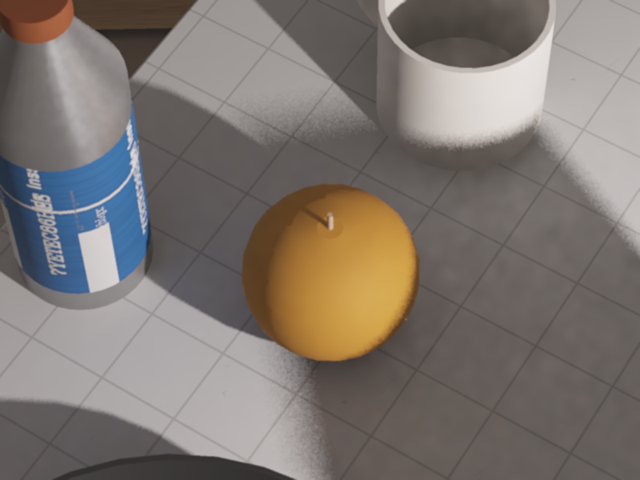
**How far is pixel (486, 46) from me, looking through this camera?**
Approximately 1.025 m

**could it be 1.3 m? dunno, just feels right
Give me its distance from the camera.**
Approximately 1.025 m

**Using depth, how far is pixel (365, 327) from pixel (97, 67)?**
Approximately 0.166 m

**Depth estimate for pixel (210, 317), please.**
Approximately 0.944 m

